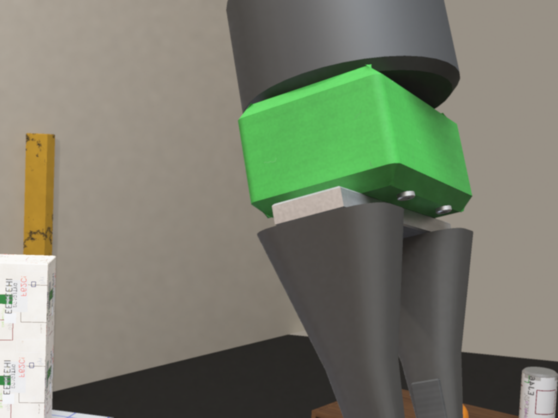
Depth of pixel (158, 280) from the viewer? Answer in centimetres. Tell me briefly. That's 449.1 cm.
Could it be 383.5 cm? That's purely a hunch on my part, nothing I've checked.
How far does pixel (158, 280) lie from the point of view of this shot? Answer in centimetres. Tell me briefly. Estimated at 449.1 cm.
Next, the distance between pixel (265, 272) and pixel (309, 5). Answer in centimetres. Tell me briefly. Approximately 495.1 cm.
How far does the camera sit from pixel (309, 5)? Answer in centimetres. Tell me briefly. I'd say 25.3 cm.
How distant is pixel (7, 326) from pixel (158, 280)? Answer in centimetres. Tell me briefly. Roughly 363.1 cm.
